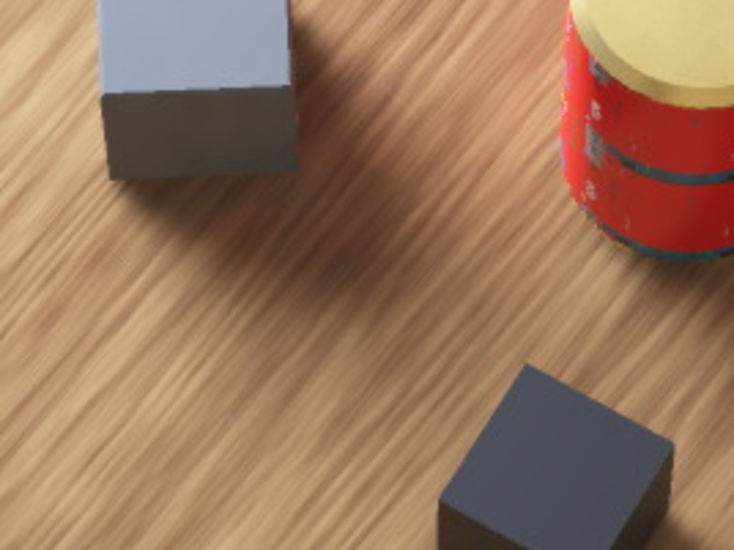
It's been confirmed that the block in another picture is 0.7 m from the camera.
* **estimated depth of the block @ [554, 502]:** 1.5 m
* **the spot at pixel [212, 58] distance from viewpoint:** 1.6 m
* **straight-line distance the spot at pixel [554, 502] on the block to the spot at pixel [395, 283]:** 0.1 m
